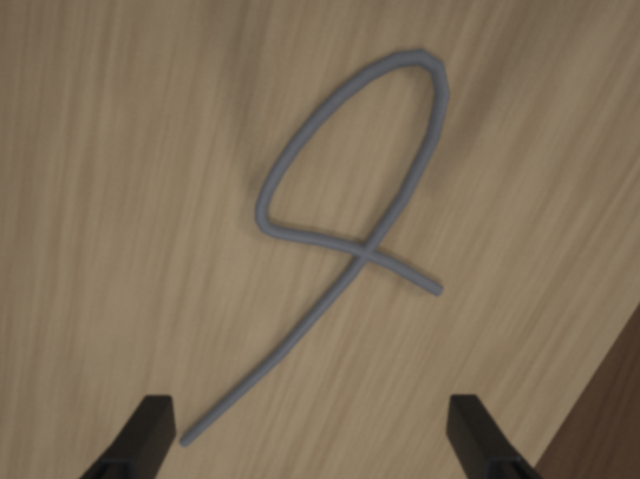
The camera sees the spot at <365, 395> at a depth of 20.2 centimeters.
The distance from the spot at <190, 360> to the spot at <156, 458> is 12.6 centimeters.
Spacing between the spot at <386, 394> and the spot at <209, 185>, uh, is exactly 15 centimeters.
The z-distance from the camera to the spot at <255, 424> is 20.6 centimeters.
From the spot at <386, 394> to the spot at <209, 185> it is 15 centimeters.
